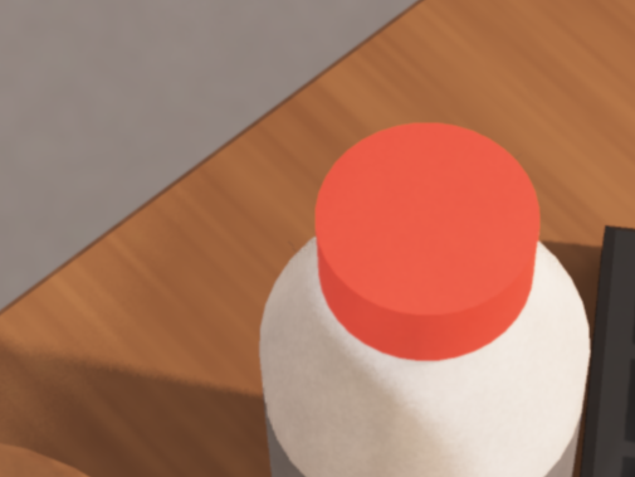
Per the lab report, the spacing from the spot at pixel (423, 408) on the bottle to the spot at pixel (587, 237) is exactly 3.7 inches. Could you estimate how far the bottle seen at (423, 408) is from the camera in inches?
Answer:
9.6 inches
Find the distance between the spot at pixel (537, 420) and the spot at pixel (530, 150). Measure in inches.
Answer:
3.8 inches
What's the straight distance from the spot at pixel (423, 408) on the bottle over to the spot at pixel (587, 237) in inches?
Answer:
3.7 inches
